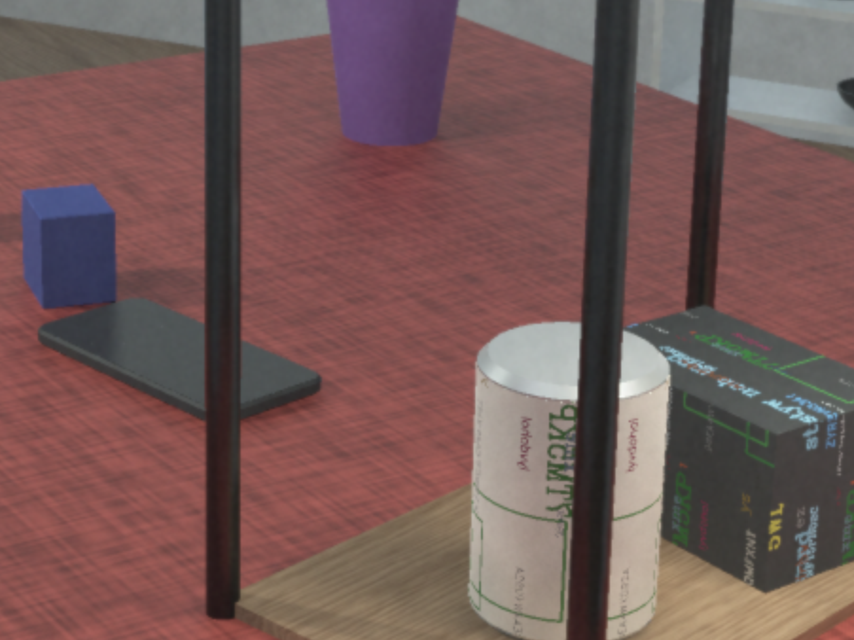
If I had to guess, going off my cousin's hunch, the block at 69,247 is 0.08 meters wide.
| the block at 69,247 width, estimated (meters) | 0.05 |
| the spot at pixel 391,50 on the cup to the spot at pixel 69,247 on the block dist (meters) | 0.34 |
